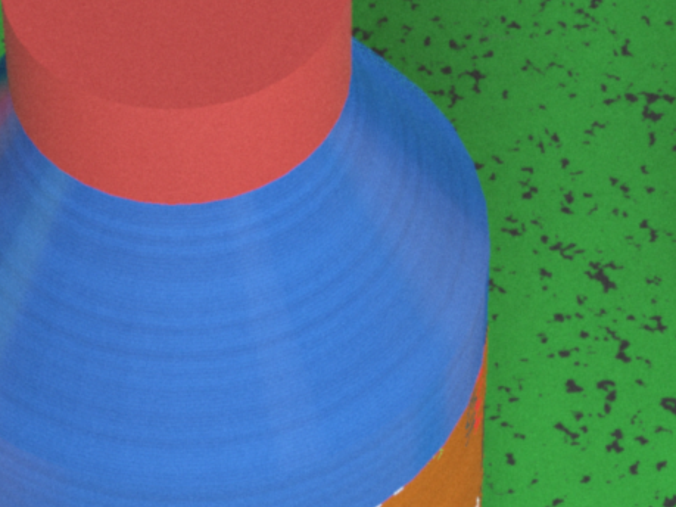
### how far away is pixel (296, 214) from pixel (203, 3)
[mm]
21 mm.

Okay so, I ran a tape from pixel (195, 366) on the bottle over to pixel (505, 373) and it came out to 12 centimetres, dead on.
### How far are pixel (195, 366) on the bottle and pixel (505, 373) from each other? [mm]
120 mm.

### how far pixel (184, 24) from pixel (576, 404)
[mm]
137 mm.

